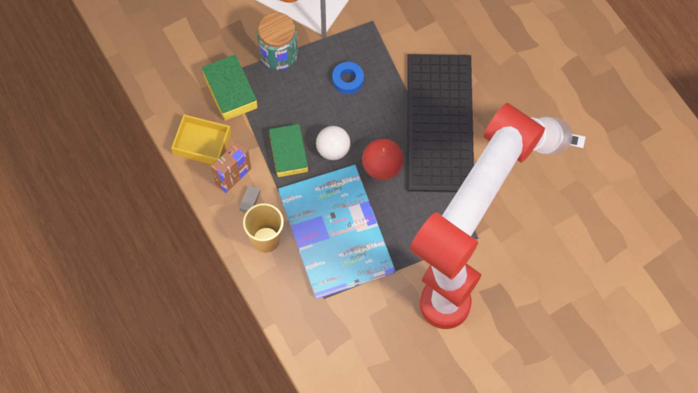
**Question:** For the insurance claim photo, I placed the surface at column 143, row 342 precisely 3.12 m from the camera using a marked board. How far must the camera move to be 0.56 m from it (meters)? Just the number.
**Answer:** 2.56

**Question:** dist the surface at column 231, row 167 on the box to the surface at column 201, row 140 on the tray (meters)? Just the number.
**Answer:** 0.14

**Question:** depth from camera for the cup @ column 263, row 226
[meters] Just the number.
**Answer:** 2.39

